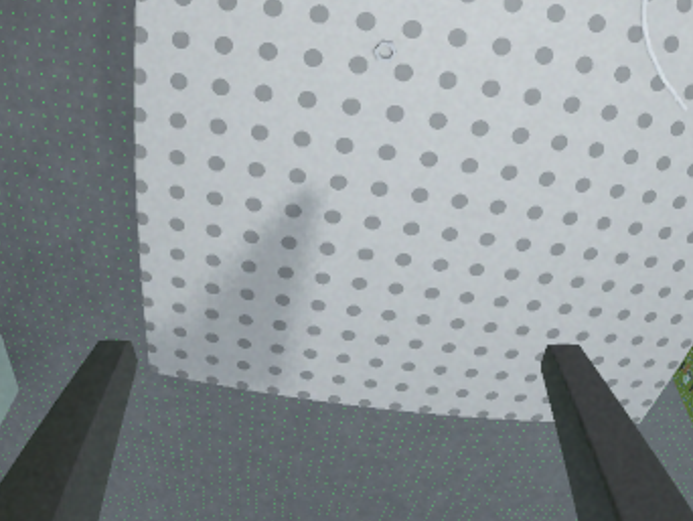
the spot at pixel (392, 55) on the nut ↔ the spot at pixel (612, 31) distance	150 millimetres
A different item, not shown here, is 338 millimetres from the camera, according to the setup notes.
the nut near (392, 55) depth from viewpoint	360 millimetres
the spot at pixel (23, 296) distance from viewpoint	1513 millimetres
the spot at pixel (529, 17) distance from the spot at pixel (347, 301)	266 millimetres
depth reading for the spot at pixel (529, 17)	344 millimetres
